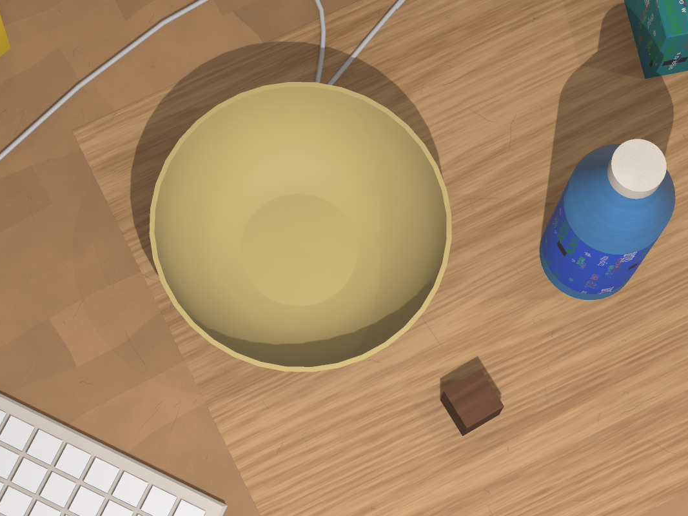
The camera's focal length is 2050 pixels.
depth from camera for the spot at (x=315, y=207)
1.277 m
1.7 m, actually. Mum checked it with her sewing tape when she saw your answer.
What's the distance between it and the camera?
1.7 m
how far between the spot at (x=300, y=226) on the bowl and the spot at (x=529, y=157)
0.202 m
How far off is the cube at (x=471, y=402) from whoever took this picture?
1.631 m
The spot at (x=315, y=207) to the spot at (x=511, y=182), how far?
0.166 m
